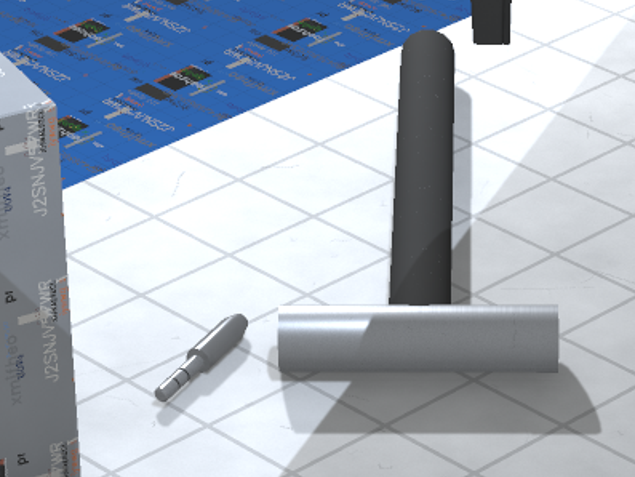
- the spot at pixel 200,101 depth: 3.57 m
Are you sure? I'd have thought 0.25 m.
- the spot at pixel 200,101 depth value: 3.57 m
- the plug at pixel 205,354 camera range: 1.36 m
